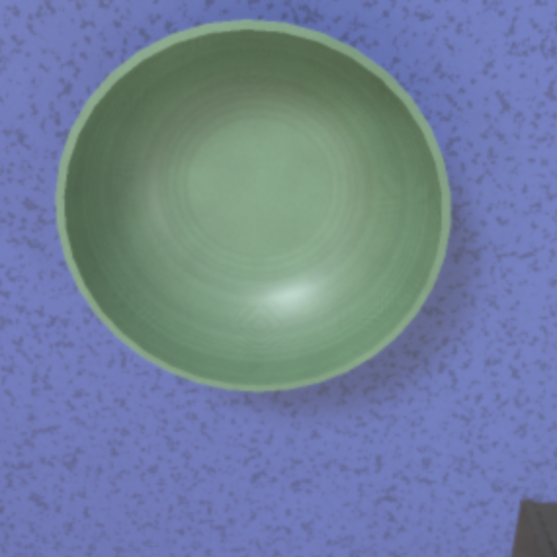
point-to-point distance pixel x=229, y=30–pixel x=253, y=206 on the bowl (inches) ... 3
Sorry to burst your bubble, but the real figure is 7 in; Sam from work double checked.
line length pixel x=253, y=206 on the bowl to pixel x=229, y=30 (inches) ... 7
